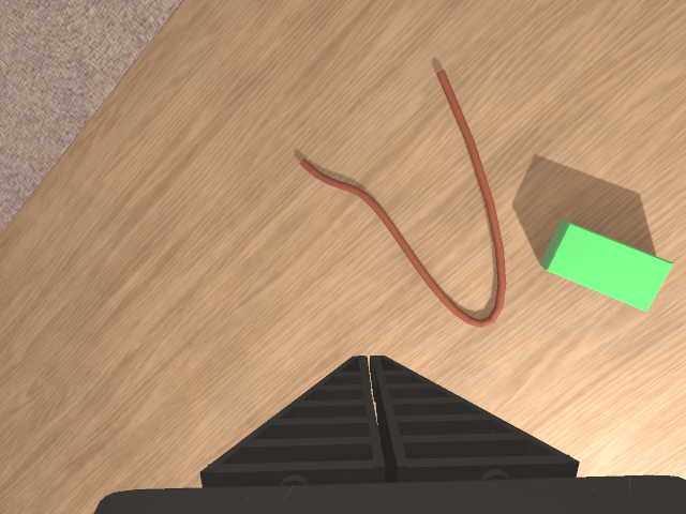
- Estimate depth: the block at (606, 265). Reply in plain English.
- Close to 321 mm.
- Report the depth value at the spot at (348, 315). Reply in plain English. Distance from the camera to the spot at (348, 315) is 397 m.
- About 397 mm, going by the photo. Is 397 m a typo?
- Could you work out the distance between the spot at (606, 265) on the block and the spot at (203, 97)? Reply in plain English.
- approx 324 mm
